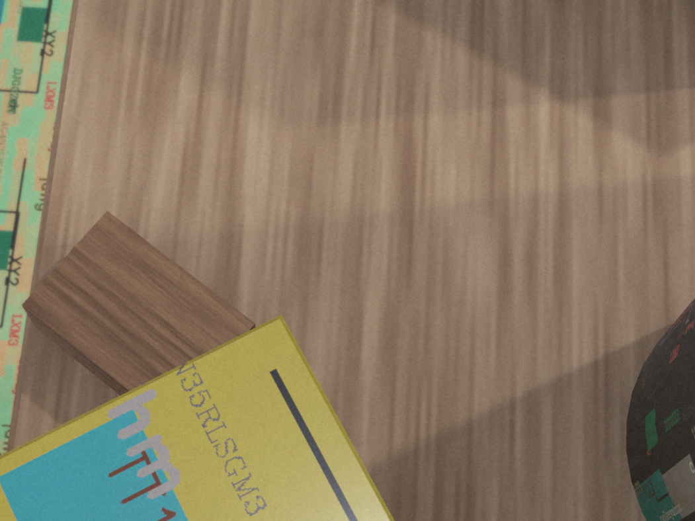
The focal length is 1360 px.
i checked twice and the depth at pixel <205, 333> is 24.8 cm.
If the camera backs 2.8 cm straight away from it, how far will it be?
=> 27.6 cm
